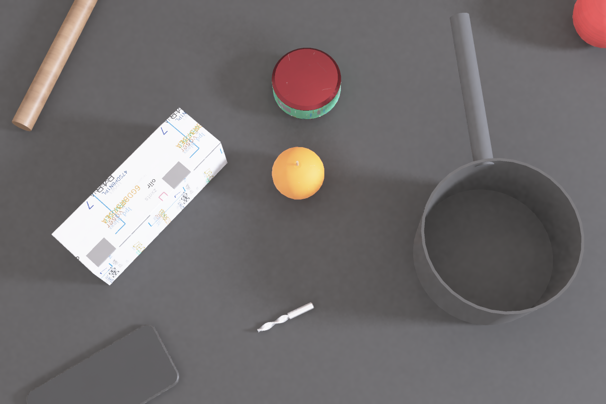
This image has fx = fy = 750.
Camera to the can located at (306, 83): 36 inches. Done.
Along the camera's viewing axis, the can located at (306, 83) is 36 inches out.
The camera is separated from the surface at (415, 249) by 34 inches.
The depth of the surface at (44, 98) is 37 inches.
